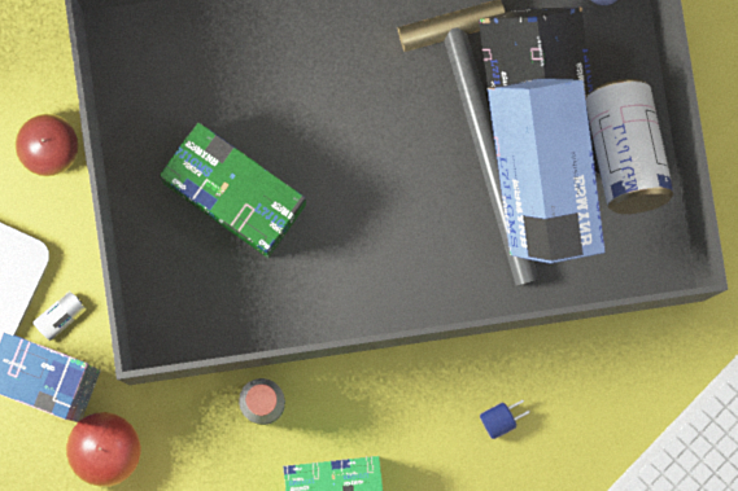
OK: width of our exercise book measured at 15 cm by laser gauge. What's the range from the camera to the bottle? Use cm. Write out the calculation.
True size ≈ 4.7 cm
Endpoints: (245, 385), (278, 418)
Apparent size = √((278 - 245)² + (418 - 385)²) = 47 px
Focal length ≈ 2750 px
Distance = focal length × true size / apparent size = 2750 × 4.7 / 47 = 275.0 cm
